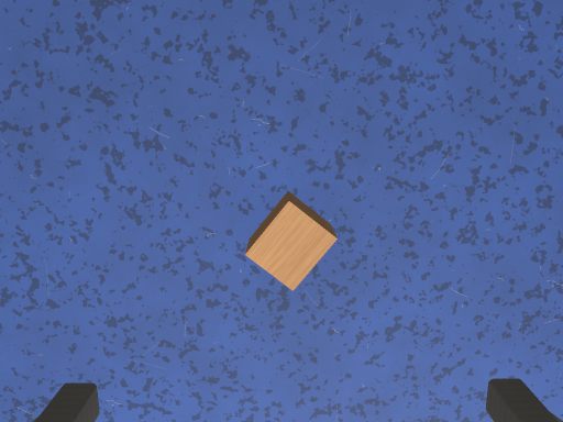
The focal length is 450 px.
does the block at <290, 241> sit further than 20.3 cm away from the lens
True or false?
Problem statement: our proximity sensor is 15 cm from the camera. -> True.
